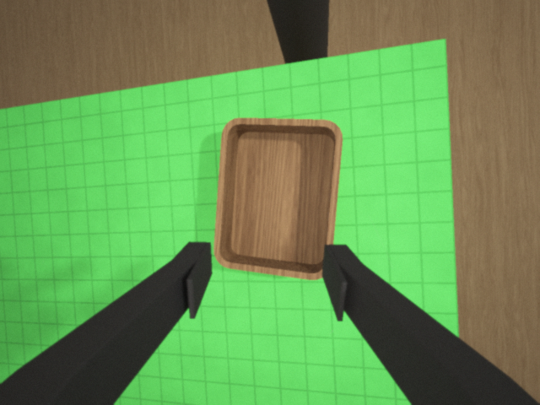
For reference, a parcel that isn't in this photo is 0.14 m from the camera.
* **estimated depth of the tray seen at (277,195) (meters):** 0.358
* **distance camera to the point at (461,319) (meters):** 1.113
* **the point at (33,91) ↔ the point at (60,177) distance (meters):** 1.61
